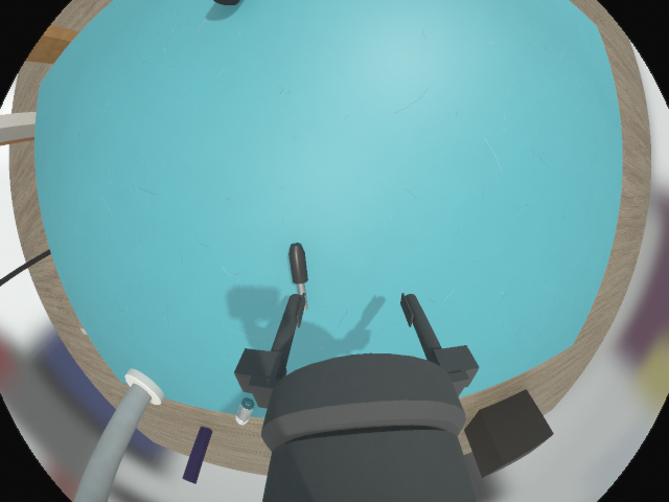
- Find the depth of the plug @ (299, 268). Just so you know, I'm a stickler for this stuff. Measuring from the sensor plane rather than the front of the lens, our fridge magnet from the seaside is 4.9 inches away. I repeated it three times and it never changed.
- 6.8 inches.
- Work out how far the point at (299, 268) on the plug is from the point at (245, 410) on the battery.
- 9.6 inches.
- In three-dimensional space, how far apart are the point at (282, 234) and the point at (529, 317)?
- 13.1 inches.
